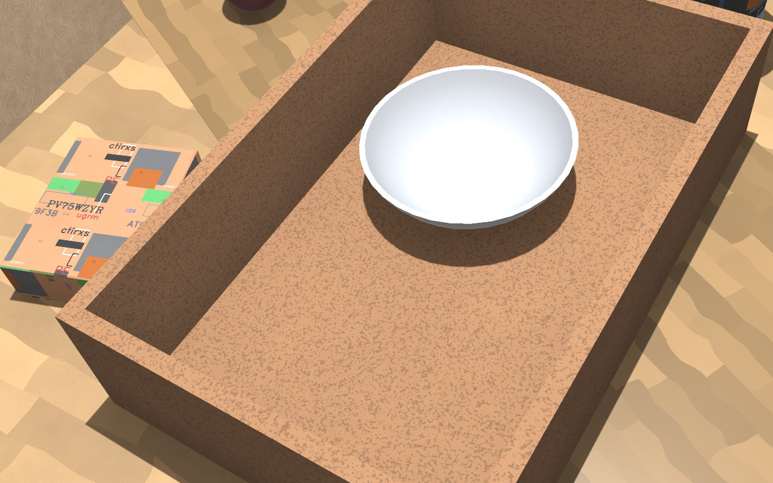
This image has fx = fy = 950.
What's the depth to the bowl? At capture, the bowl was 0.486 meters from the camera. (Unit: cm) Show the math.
Depth = 48.6 cm, as given
No estimate is needed, so the answer is 48.6 cm.
